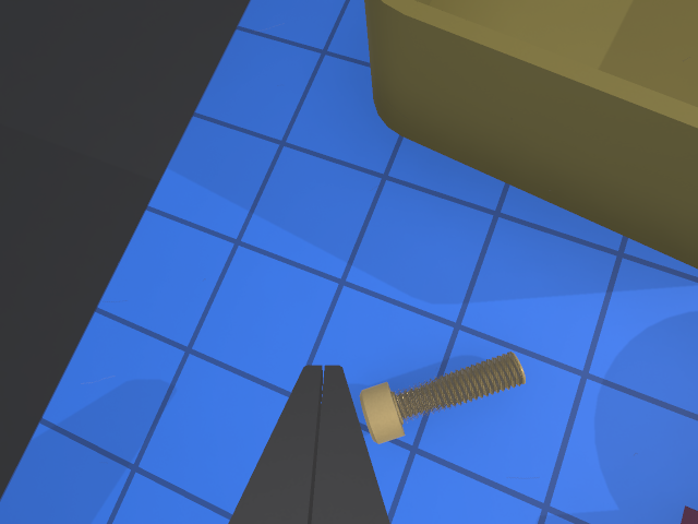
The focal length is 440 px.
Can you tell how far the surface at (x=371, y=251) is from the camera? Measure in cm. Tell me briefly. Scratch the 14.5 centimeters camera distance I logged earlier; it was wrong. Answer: 17.7 centimeters, roughly.
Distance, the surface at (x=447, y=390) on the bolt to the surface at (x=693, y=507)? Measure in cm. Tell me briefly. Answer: I'd say 8.9 centimeters.
